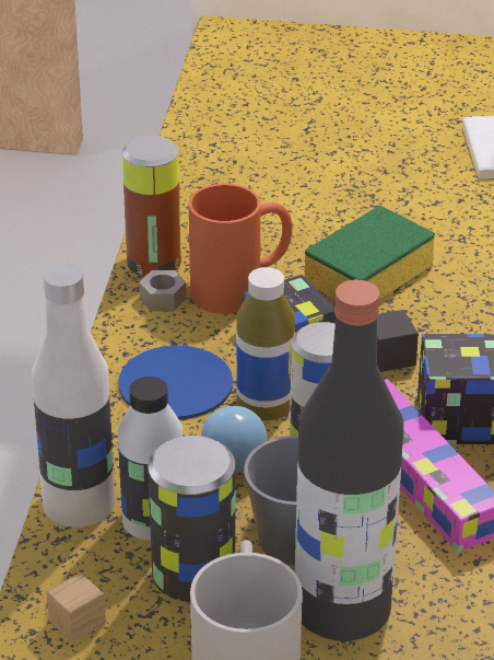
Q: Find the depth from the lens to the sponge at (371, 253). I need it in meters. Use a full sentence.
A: The range from the camera to the sponge at (371, 253) is 1.76 meters.
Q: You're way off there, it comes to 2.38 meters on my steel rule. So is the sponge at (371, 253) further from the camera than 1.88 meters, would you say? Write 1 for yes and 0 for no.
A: 1
